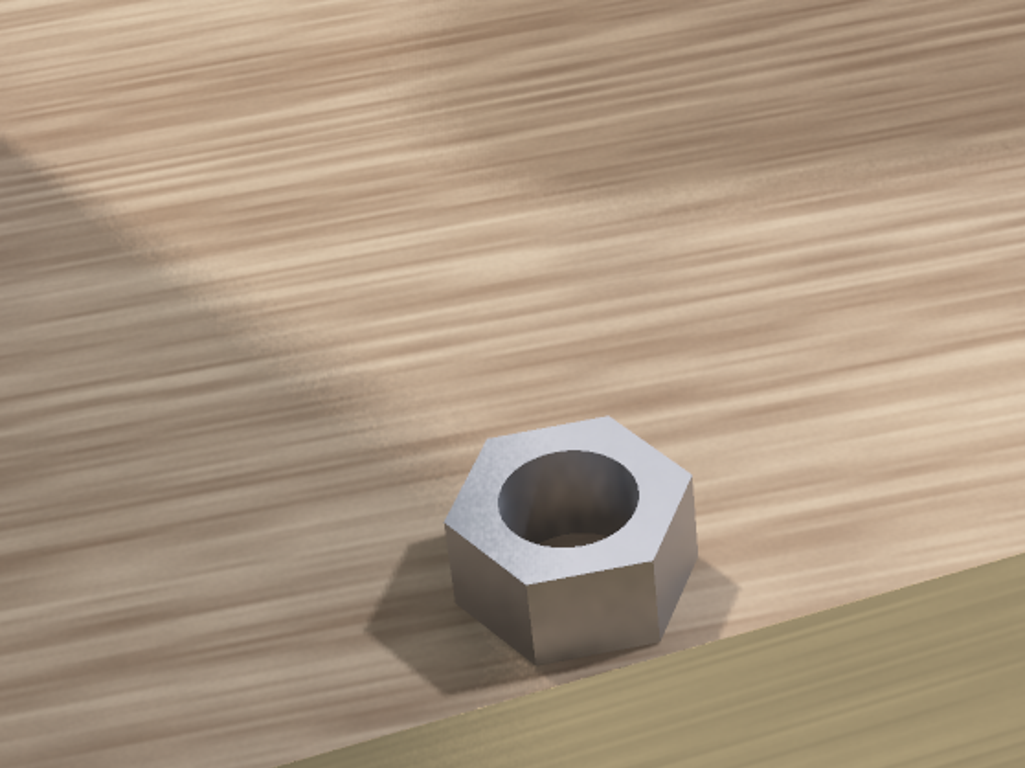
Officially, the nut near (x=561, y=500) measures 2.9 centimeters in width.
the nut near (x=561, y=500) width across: 2.9 centimeters
